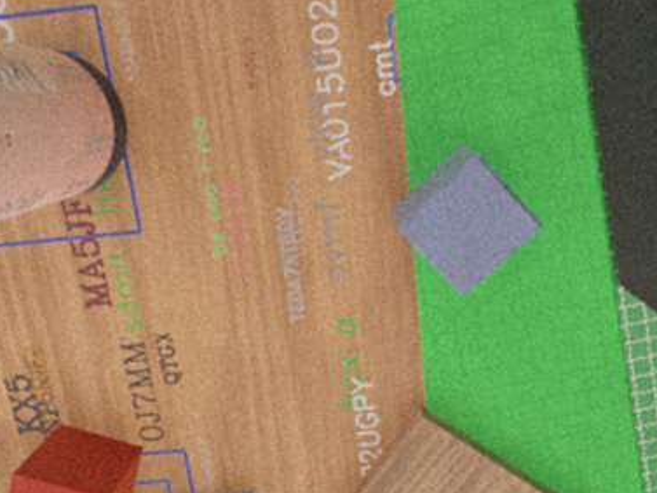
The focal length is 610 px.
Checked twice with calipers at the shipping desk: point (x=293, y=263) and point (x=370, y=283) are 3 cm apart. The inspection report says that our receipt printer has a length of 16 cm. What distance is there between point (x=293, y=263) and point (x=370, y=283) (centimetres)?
3 centimetres
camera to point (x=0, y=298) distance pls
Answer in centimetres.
24.4 centimetres
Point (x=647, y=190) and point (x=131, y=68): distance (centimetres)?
63.4 centimetres
